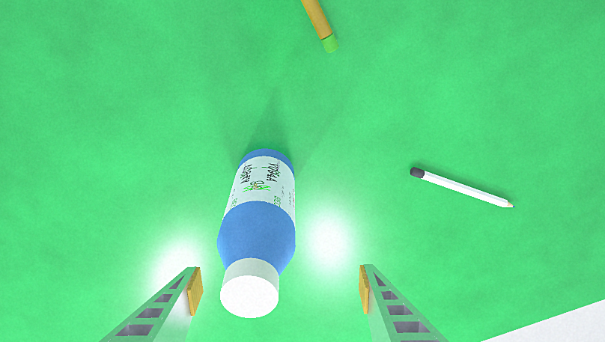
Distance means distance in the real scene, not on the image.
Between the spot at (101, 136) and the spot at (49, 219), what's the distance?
Approximately 10.5 centimetres.
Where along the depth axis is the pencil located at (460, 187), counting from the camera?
Approximately 30.6 centimetres.
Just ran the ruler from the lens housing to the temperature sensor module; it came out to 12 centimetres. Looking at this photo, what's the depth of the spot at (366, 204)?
Approximately 32 centimetres.
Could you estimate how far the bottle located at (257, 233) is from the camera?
Approximately 20.1 centimetres.
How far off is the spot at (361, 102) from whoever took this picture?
Approximately 27.6 centimetres.
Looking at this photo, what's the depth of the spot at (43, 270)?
Approximately 34.5 centimetres.
